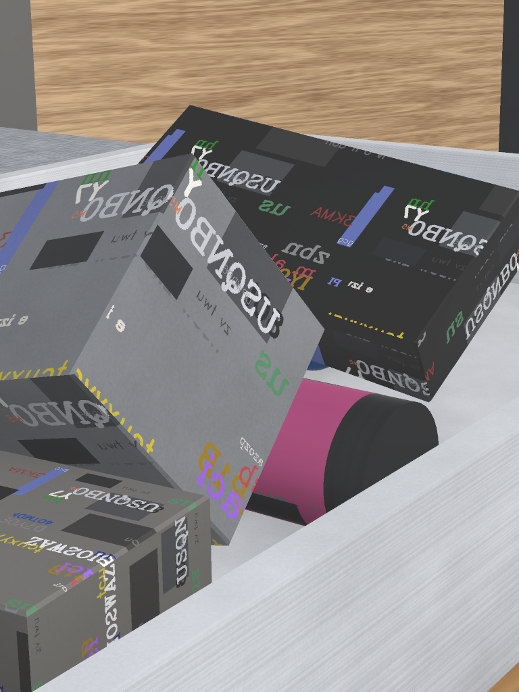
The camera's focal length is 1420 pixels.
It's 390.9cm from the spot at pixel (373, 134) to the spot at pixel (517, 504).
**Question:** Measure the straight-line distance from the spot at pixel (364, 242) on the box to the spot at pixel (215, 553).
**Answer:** around 14.4cm

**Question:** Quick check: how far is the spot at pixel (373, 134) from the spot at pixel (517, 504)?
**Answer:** 390.9cm

